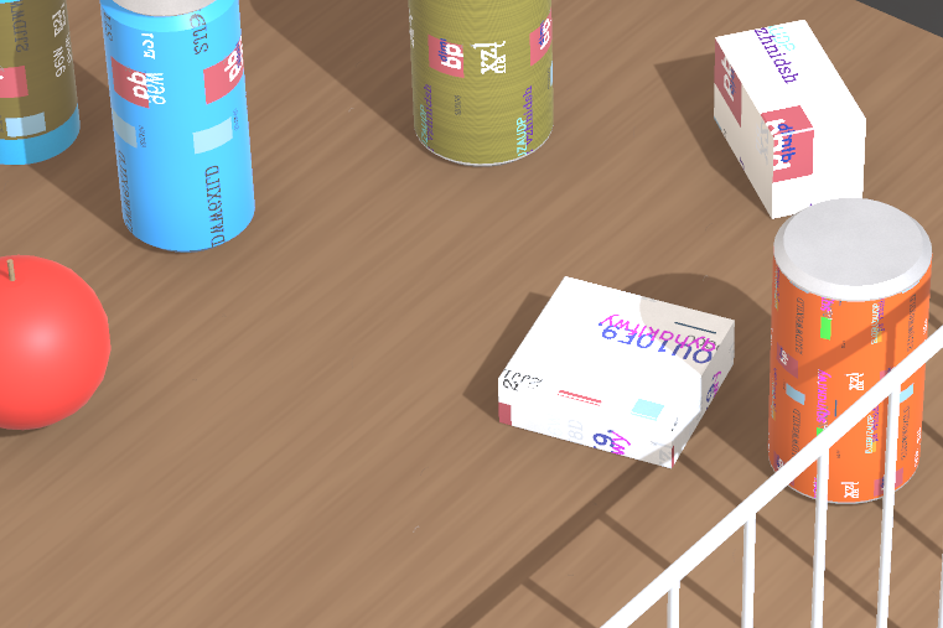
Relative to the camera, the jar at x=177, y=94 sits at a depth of 1.85 m.
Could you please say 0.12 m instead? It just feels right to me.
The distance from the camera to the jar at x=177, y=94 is 1.85 m.
